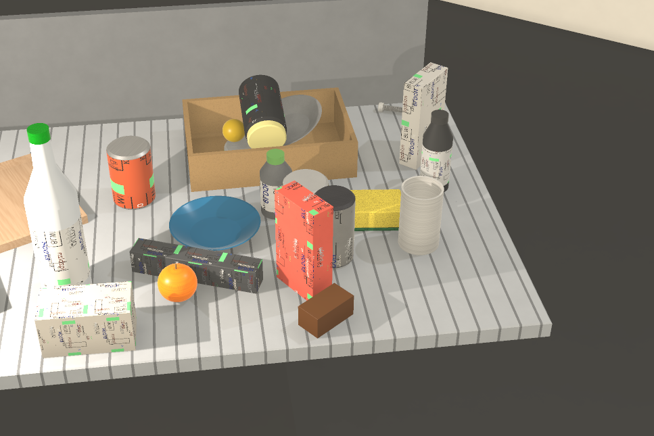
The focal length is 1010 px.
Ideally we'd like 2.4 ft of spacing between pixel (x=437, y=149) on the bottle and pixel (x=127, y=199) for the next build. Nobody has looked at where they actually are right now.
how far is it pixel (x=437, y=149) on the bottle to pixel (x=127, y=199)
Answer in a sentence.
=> Measured in 3D, the distance from pixel (x=437, y=149) on the bottle to pixel (x=127, y=199) is 1.8 ft.
